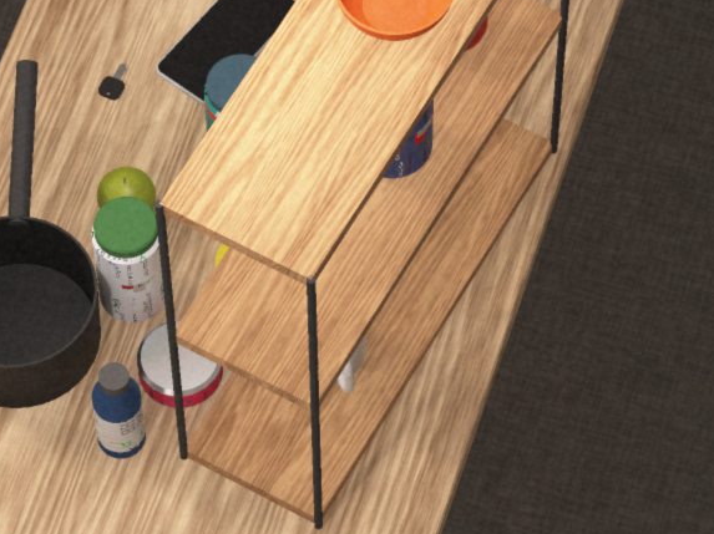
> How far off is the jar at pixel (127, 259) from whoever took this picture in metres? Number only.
3.88
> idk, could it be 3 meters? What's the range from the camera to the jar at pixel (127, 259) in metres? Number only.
3.88
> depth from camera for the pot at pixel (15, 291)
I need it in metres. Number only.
4.01
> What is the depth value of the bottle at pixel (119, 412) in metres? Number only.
3.84
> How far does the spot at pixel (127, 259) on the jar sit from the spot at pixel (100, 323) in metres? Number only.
0.13
